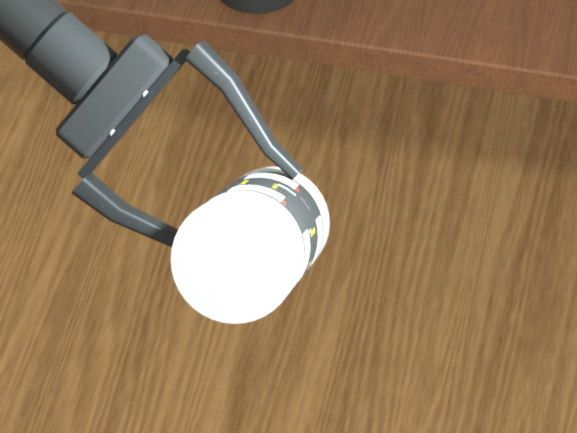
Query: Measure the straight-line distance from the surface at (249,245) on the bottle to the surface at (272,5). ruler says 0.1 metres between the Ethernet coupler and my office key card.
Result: Approx. 0.65 metres.
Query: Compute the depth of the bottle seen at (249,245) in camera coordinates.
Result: Approx. 1.46 metres.
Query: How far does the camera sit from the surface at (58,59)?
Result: Approx. 1.59 metres.
